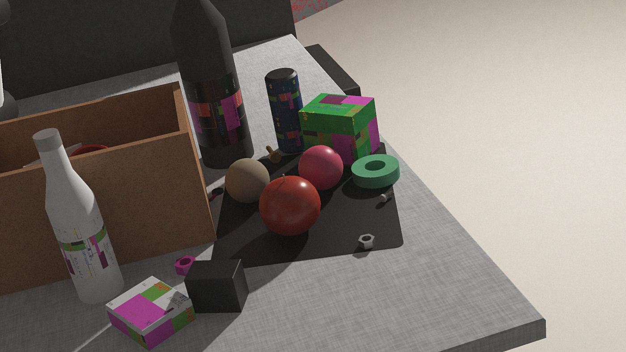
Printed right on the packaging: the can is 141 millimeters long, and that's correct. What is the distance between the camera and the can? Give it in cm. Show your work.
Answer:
Physical span = 14.1 cm (from the question)
Edge pixels: (279, 68), (296, 153)
Apparent span = sqrt((296 - 279)^2 + (153 - 68)^2) = 87 px
Focal length ≈ 780 px
Distance = focal length * physical span / apparent span = 780 * 14.1 / 87 = 126.4 cm
